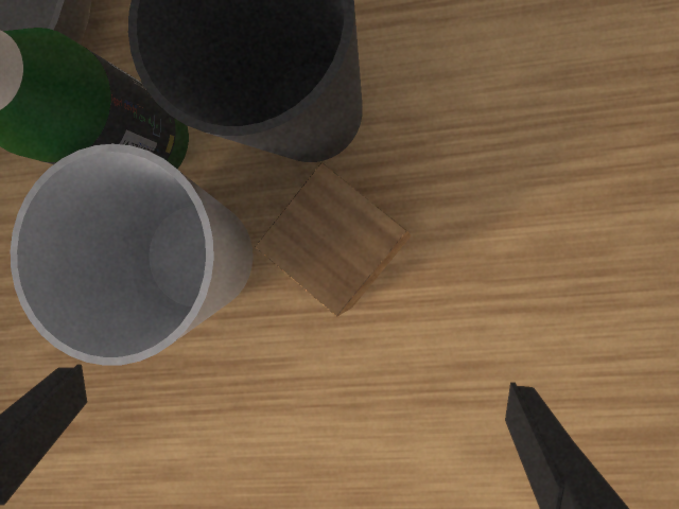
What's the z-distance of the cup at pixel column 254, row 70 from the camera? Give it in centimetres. 25.6 cm
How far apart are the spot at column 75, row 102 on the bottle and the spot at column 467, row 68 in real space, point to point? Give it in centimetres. 17.4 cm
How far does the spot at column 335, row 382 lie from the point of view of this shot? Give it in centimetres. 27.5 cm
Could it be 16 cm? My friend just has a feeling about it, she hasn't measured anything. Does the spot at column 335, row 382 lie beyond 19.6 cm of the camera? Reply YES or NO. YES
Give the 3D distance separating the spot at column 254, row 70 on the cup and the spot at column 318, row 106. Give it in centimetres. 9.5 cm
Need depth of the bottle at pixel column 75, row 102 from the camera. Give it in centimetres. 20.3 cm
